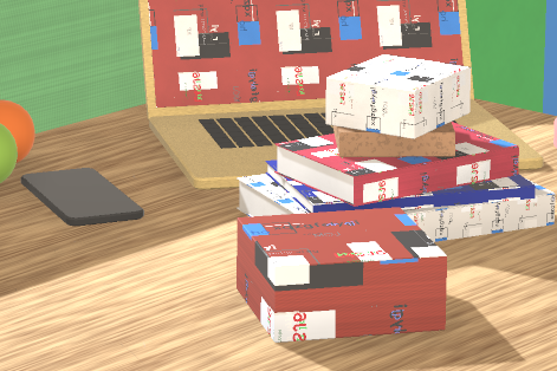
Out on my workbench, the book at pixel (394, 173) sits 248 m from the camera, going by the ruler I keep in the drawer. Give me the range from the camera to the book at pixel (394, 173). About 248 centimetres, going by the photo. Is 248 m a typo?
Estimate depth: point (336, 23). Its depth is about 293 centimetres.
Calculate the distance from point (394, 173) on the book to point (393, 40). I'd say 49 centimetres.
